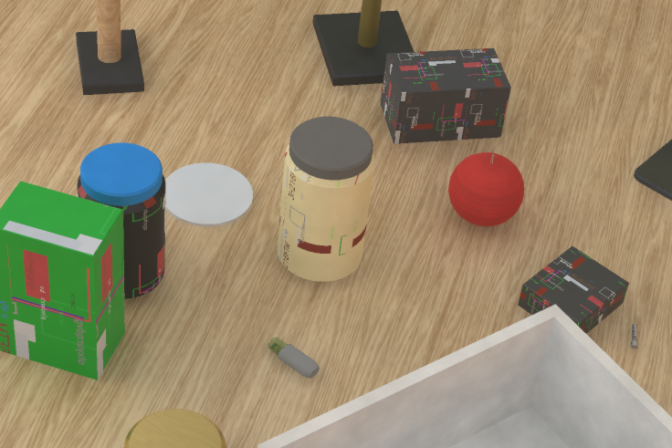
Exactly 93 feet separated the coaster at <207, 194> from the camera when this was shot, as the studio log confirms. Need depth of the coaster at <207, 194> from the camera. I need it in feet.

I think there's been a mix-up: it looks like 5 feet, not 93 feet.

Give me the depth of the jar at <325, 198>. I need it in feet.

4.5 feet

